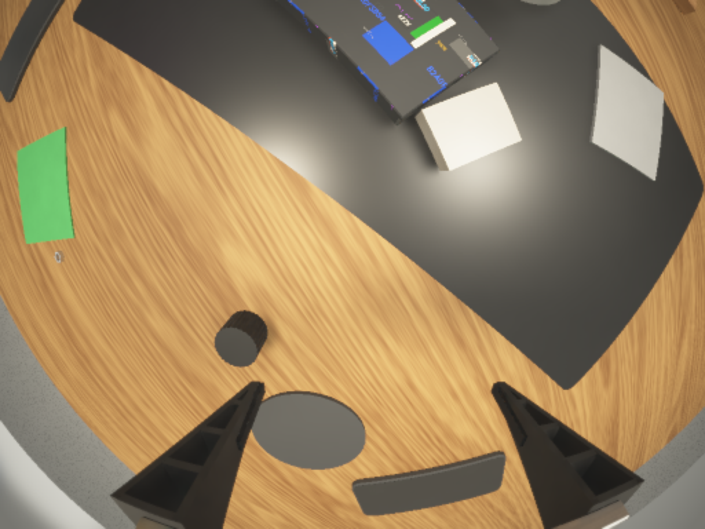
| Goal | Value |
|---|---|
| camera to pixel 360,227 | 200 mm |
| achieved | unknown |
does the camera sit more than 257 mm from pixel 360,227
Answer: no
